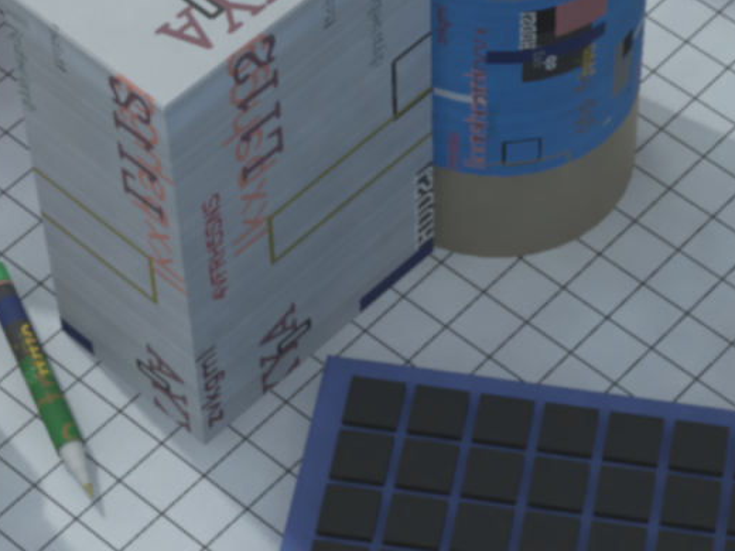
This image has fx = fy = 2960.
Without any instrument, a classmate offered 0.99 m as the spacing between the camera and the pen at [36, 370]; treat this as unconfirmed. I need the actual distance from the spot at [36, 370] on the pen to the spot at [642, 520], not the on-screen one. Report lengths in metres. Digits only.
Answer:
0.186
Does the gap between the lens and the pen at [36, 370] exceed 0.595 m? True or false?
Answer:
True
